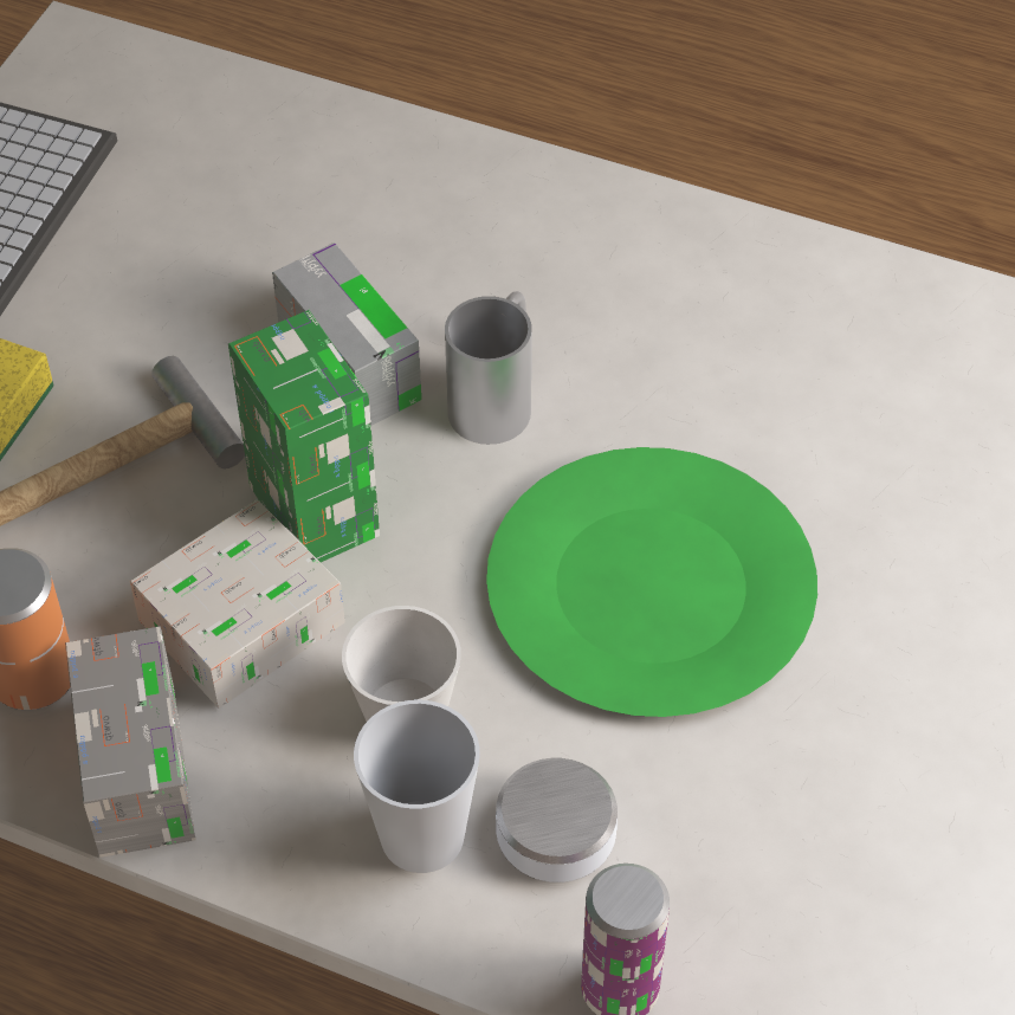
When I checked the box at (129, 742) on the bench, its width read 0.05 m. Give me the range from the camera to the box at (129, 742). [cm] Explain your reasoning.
Real size ~ 5.0 cm (your figure)
Edge pixels: (78, 749), (179, 734)
Size in pixels = sqrt((179 - 78)**2 + (749 - 734)**2) = 102 px
Focal length ~ 2280 px
Distance = focal length * real size / size in pixels = 2280 * 5.0 / 102 = 111.8 cm
